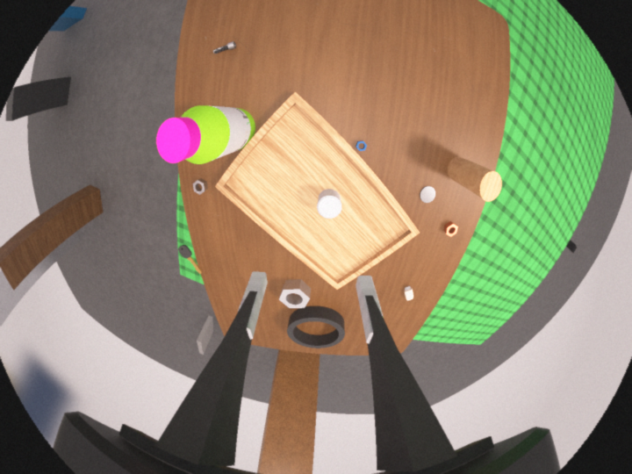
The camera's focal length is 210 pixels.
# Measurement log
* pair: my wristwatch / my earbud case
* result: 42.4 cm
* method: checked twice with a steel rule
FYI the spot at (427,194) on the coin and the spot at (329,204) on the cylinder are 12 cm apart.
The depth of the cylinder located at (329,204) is 20.6 cm.
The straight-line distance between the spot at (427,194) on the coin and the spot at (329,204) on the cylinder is 12 cm.
